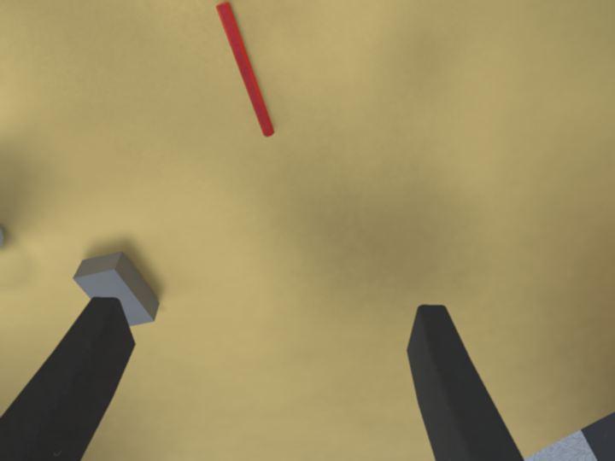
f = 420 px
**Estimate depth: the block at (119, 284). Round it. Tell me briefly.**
33cm.

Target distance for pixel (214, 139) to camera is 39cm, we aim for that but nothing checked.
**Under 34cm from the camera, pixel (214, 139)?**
yes

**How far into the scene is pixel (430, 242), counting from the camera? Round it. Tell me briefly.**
Roughly 35cm from the viewpoint.

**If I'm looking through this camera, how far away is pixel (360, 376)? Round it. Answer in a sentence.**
That's 47cm.

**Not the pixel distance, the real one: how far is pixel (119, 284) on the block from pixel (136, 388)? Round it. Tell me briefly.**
19cm

